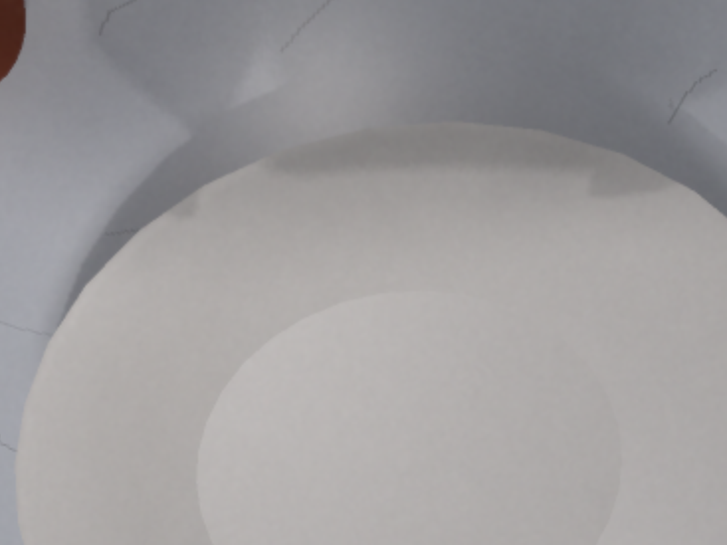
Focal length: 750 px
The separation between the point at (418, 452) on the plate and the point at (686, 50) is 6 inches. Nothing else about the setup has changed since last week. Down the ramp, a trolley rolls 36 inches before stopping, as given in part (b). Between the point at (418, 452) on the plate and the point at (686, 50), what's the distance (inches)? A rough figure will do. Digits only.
6
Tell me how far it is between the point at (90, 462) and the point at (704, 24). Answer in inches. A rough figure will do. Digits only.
9
